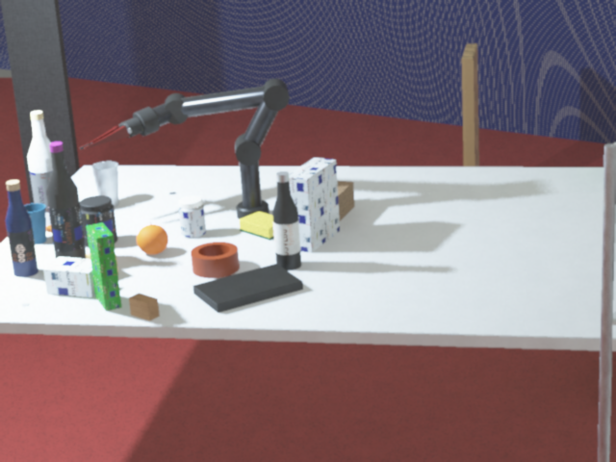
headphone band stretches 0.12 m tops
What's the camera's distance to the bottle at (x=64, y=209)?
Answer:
~3.15 m
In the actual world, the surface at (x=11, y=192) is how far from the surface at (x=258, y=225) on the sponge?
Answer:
~0.61 m
